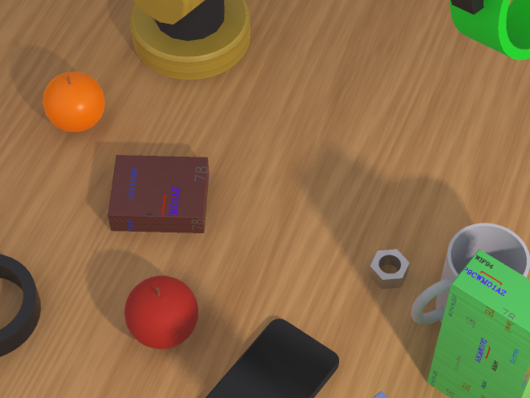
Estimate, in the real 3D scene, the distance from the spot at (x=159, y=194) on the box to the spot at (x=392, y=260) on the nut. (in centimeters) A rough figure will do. ~23 centimetres
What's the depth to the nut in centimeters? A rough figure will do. ~104 centimetres
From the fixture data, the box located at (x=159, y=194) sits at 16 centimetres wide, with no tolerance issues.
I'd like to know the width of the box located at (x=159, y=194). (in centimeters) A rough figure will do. 16 centimetres
